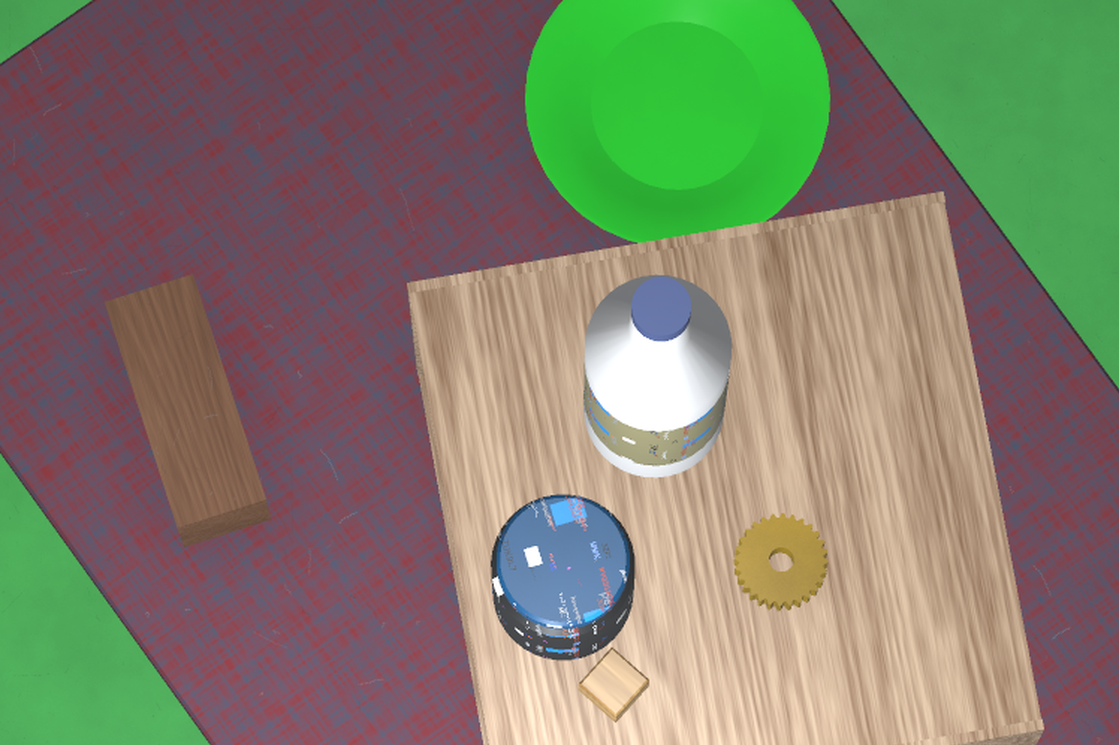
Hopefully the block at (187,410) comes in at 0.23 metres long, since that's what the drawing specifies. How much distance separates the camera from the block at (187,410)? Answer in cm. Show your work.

Real size ≈ 14.7 cm
Edge pixels: (148, 287), (228, 534)
Size in the image = √((228 - 148)² + (534 - 287)²) = 260 px
Focal length ≈ 7300 px
Depth = focal length · real size / size in the image = 7300 · 14.7 / 260 = 412.7 cm
